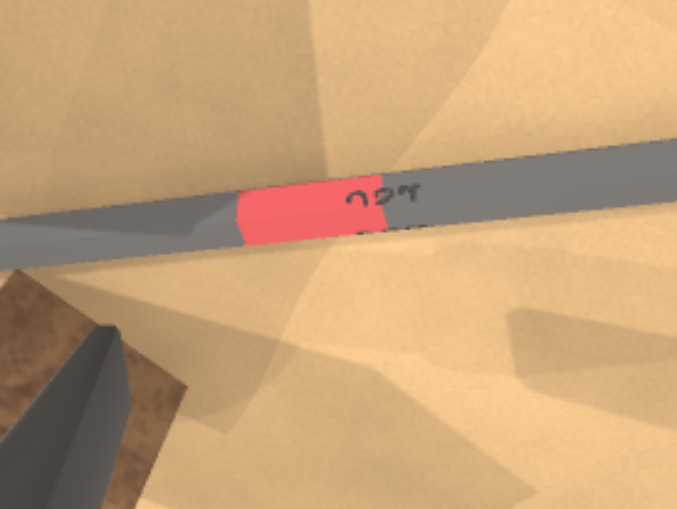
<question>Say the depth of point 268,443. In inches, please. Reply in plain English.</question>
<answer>The depth of point 268,443 is 6.5 in.</answer>
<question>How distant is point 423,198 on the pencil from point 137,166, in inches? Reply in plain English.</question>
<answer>As the crow flies, point 423,198 on the pencil to point 137,166 is 1.7 in.</answer>
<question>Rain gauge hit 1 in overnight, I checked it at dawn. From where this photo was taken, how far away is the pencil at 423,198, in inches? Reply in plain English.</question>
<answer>Seen from the camera, the pencil at 423,198 lies at a depth of 4.6 in.</answer>
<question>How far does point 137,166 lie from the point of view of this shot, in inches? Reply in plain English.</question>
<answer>Measured from the camera, point 137,166 is 5.2 in away.</answer>
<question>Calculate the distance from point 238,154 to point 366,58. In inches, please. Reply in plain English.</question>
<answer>The Euclidean distance from point 238,154 to point 366,58 measures 0.9 in.</answer>
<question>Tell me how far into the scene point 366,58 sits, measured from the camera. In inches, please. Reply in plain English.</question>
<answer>Point 366,58 sits 4.5 in from the camera.</answer>
